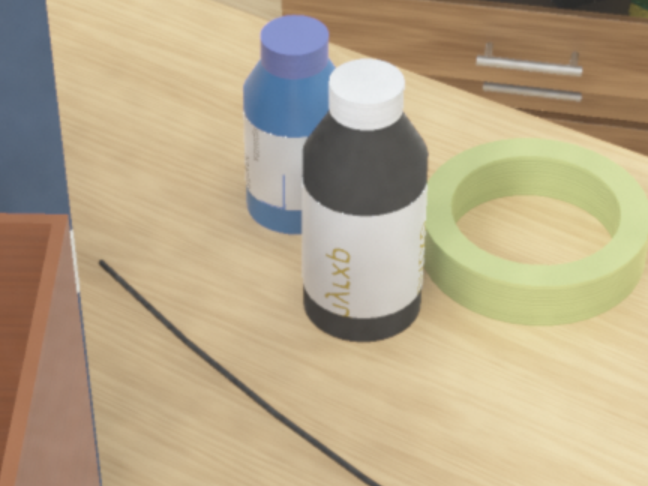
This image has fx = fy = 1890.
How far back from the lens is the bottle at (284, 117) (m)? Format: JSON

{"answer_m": 0.835}

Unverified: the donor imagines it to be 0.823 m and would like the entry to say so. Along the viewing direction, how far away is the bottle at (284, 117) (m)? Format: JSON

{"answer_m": 0.835}

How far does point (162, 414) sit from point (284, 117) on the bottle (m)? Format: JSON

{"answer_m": 0.143}

